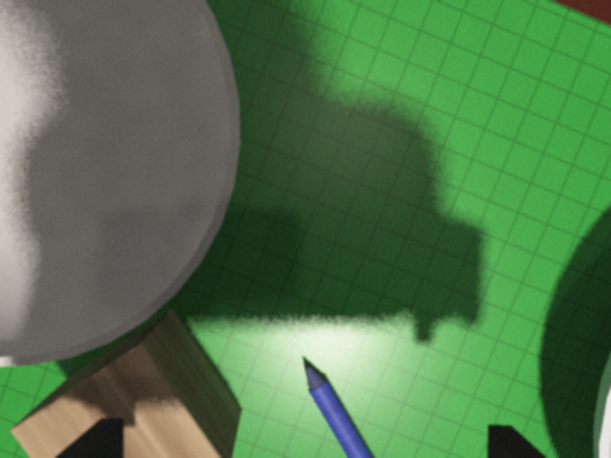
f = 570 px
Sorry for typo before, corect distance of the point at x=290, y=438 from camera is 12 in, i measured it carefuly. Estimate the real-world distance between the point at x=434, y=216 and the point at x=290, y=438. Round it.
about 6 in
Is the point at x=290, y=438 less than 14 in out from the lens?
yes
